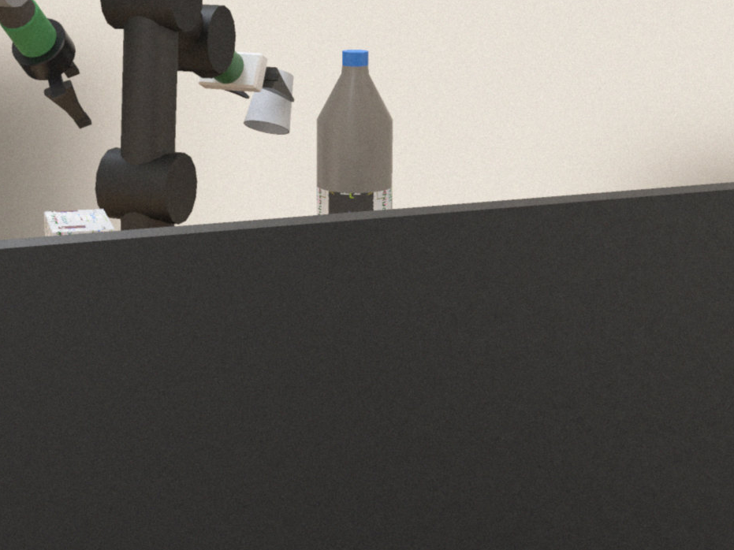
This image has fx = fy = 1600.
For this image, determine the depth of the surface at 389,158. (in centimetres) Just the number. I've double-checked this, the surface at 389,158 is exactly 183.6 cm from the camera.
183.6
